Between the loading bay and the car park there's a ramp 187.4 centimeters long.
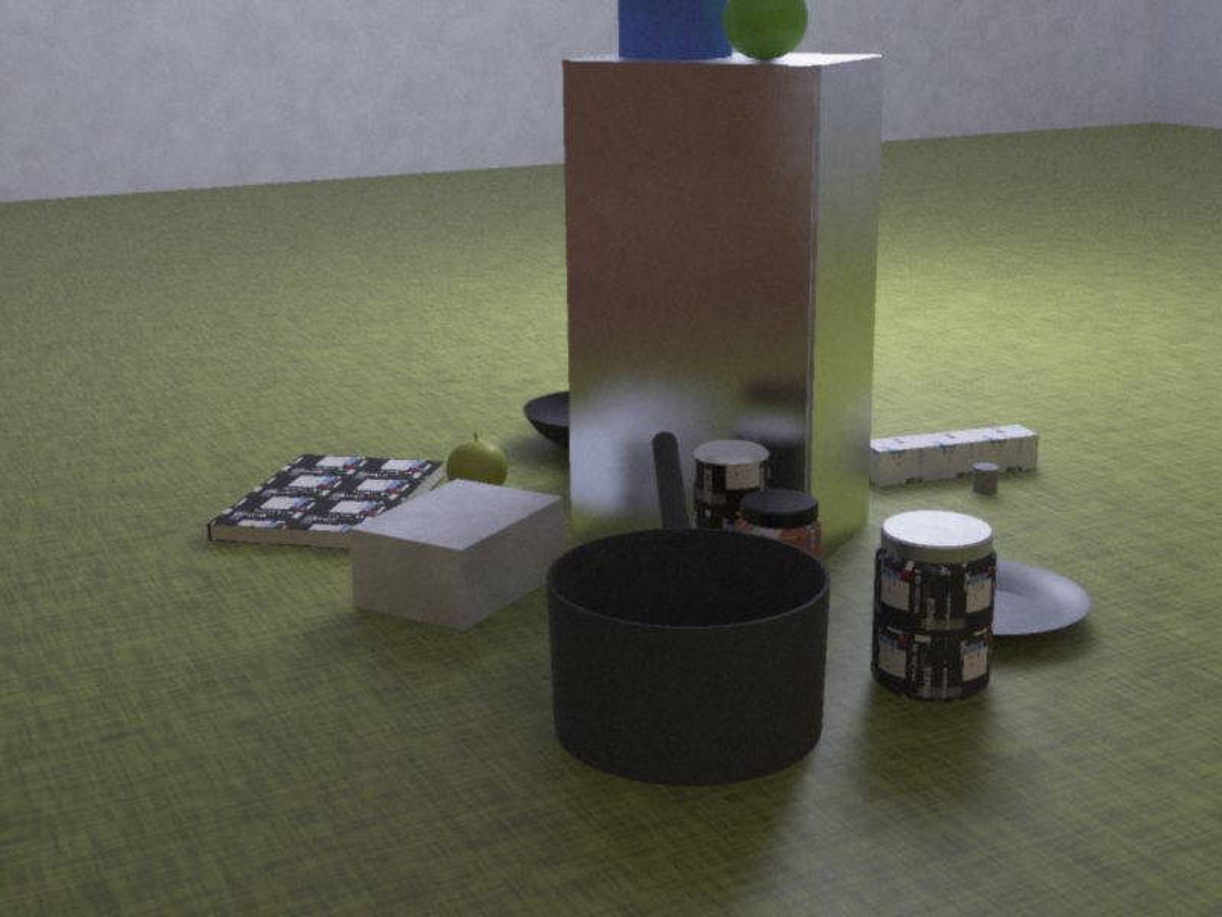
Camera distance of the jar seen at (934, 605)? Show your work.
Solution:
Actual size ≈ 14.1 cm
Endpoints: (927, 700), (938, 512)
Size in pixels = √((938 - 927)² + (700 - 512)²) = 188 px
Focal length ≈ 1640 px
Depth = focal length × actual size / size in pixels = 1640 × 14.1 / 188 = 123.0 cm
